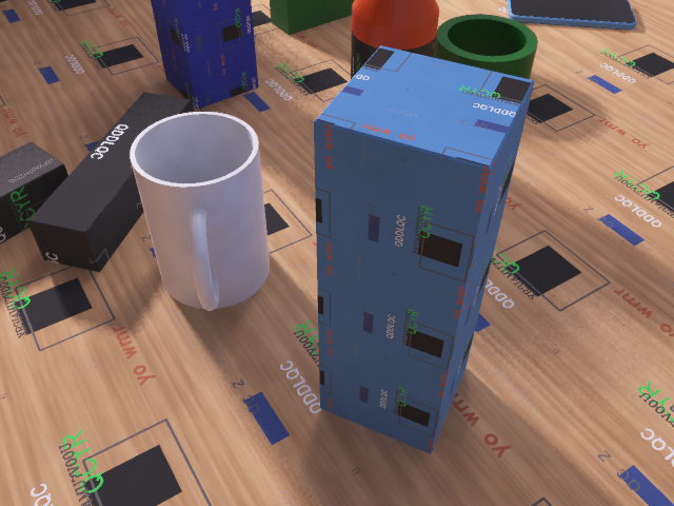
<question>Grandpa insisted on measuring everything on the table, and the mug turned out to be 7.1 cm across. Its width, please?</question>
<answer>It's 7.1 cm.</answer>
